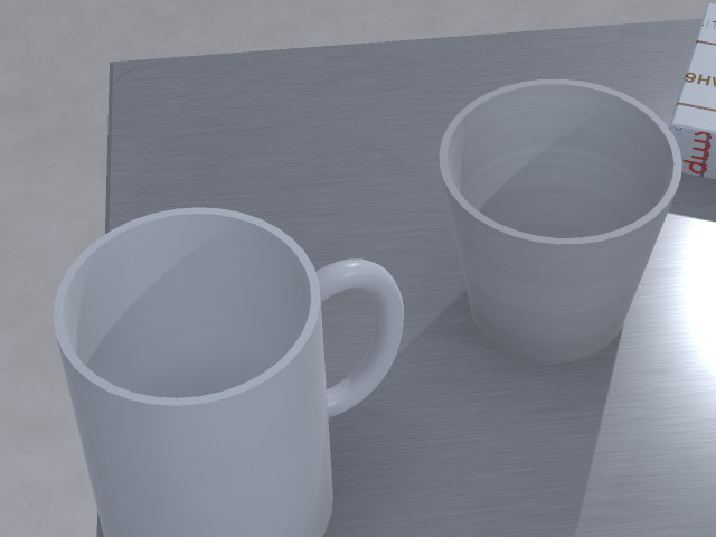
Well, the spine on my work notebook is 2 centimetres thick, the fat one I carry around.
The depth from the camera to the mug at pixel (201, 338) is 62 centimetres.
